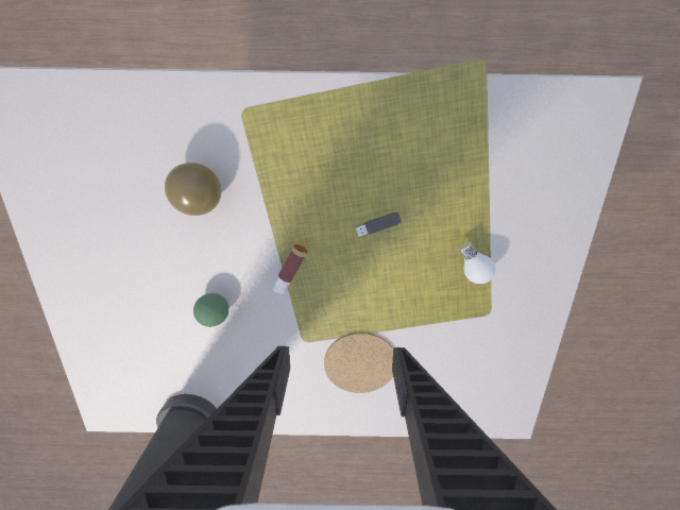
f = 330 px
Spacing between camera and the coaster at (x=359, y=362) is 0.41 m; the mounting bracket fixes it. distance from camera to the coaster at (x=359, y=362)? The camera is 0.41 m from the coaster at (x=359, y=362).
